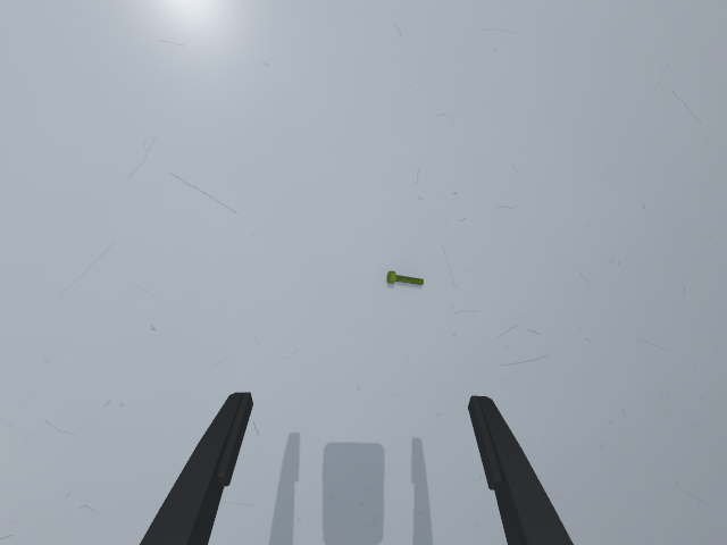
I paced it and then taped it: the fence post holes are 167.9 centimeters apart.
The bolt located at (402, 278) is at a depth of 21.6 centimeters.
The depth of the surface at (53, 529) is 19.2 centimeters.
